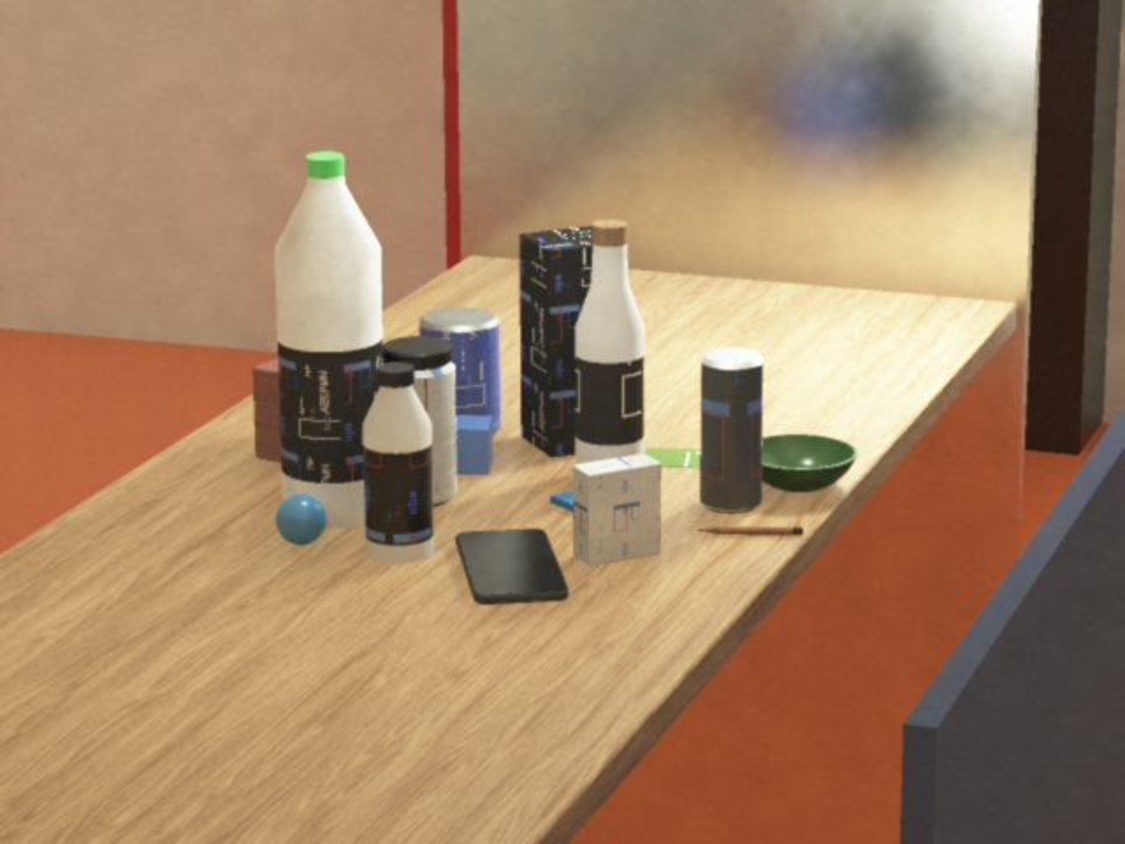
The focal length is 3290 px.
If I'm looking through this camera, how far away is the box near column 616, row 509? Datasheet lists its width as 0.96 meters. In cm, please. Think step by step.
0.96 meters can't be right, so I'll go by the picture.
Physical size ≈ 7.2 cm
Opposite edges: (573, 509), (660, 509)
Apparent size = 660 − 573 = 87 px
Depth = focal length × physical size / apparent size = 3290 × 7.2 / 87 = 272.3 cm
